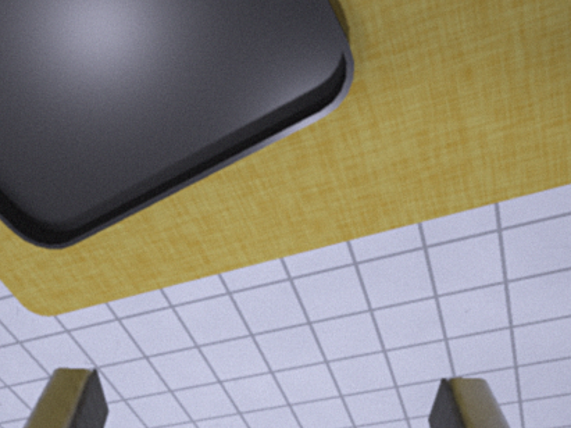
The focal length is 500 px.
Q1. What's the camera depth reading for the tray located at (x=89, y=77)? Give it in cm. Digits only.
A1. 20.1

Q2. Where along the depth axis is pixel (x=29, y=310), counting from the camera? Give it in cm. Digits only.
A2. 28.3

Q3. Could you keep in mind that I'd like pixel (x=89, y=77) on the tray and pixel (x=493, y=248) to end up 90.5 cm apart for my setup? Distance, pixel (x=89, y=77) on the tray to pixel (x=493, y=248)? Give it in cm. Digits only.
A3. 20.5

